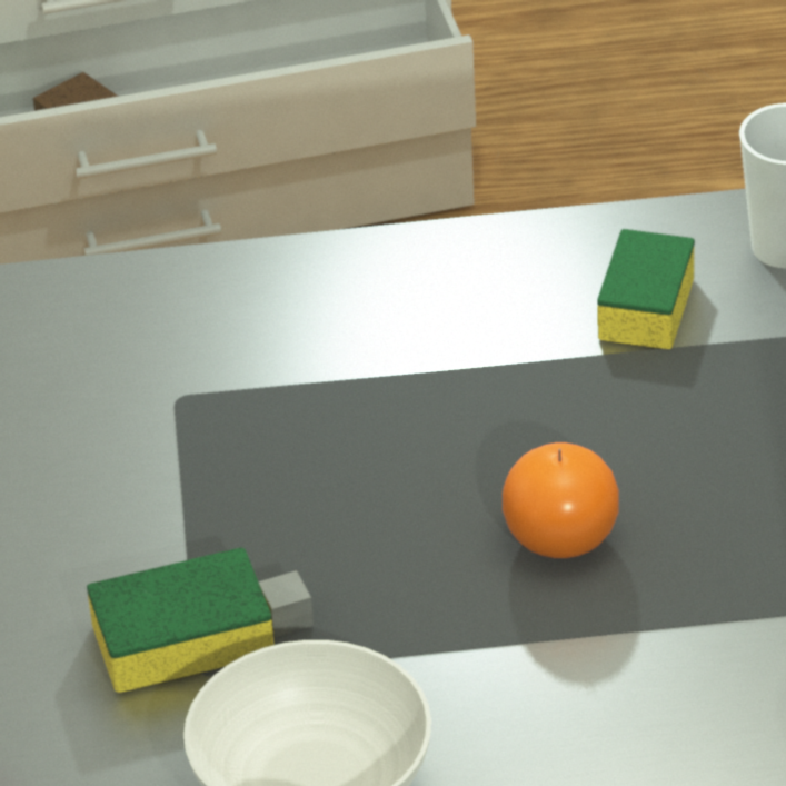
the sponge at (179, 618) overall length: 0.4 ft
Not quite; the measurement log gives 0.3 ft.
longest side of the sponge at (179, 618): 0.3 ft
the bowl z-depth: 6.3 ft
